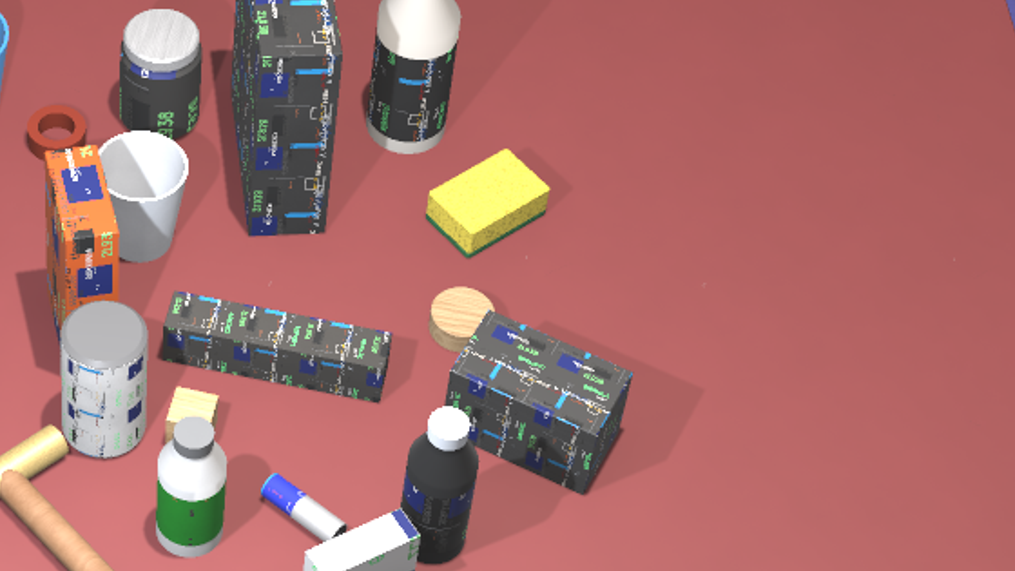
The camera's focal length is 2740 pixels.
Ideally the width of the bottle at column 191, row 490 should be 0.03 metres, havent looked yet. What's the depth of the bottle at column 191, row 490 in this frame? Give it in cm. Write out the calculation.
True span ≈ 5.0 cm
Endpoints: (159, 485), (226, 488)
Span in the image = √((226 - 159)² + (488 - 485)²) = 67 px
Distance from the camera = focal length × true span / span in the image = 2740 × 5.0 / 67 = 204.5 cm
